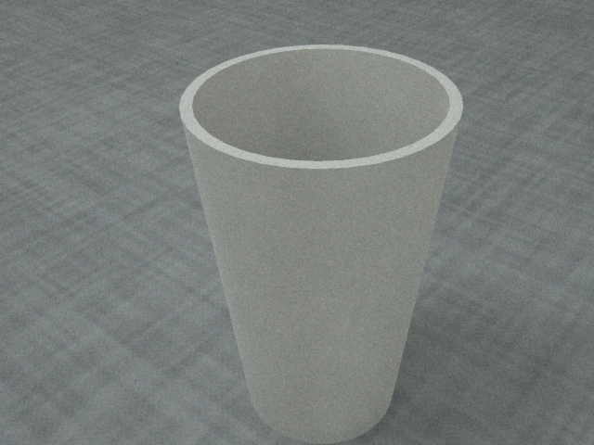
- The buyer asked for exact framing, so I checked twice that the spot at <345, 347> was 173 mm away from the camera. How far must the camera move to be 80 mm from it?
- 93 mm
